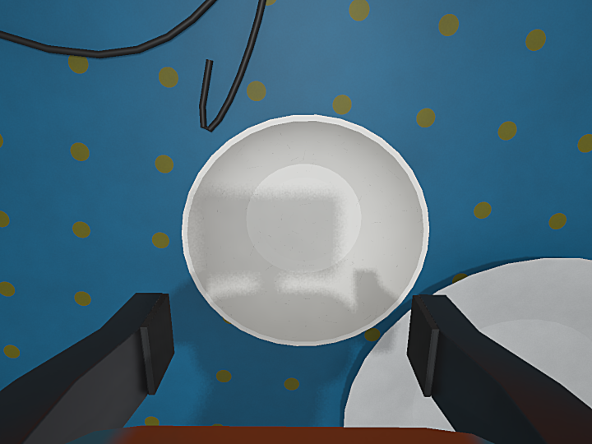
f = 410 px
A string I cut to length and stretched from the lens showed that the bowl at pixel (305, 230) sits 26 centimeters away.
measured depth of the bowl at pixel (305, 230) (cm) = 26
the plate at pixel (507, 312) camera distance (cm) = 28
